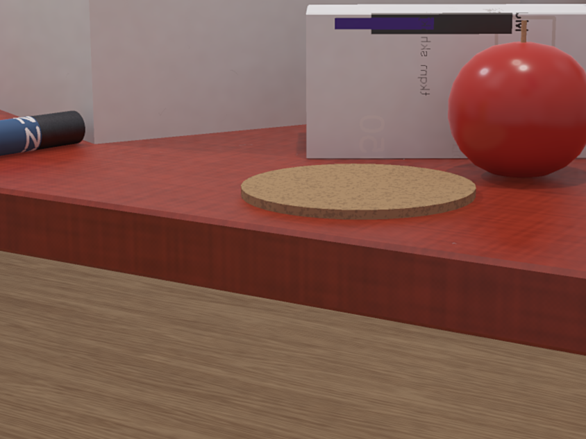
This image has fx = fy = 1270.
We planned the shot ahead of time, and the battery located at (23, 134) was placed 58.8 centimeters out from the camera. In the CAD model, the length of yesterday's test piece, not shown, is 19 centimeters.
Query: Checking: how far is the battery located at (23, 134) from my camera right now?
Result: 58.8 centimeters
